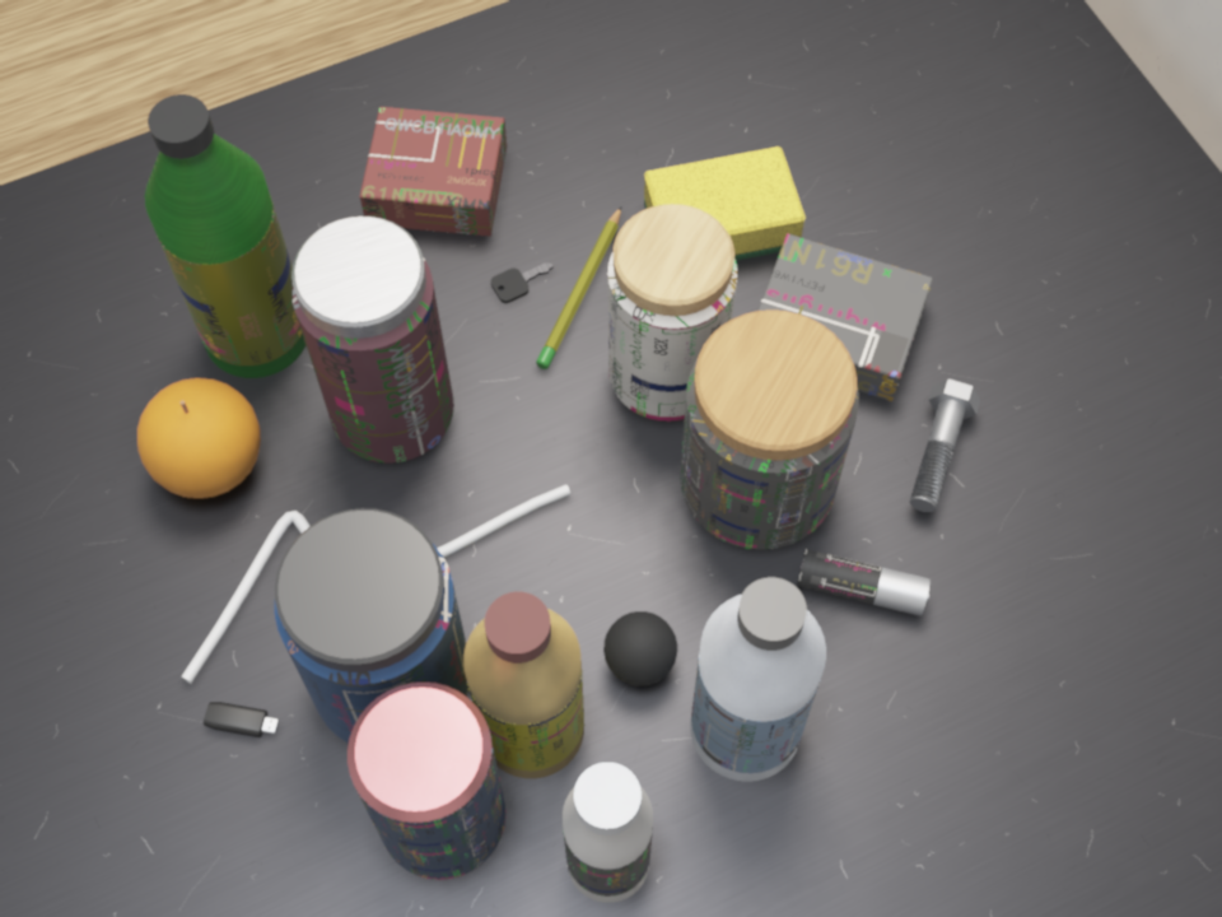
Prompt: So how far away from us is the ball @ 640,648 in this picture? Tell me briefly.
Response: It's roughly 86.4 cm from the lens.

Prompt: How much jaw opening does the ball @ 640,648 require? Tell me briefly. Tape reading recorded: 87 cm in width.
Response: About 3.8 cm, going by the photo. Is 87 cm a typo?

